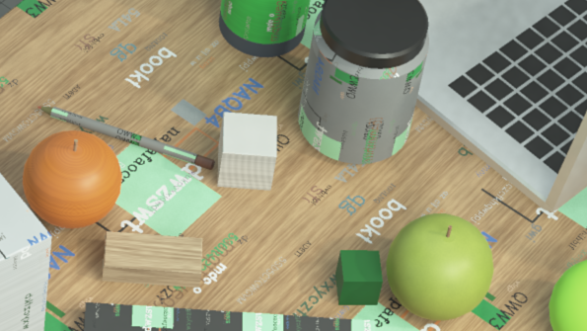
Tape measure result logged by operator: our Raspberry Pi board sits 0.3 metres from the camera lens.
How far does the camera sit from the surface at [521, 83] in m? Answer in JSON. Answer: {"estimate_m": 2}
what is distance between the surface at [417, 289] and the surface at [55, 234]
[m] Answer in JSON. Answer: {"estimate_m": 0.26}
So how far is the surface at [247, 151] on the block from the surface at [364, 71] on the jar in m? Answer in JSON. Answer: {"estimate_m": 0.1}
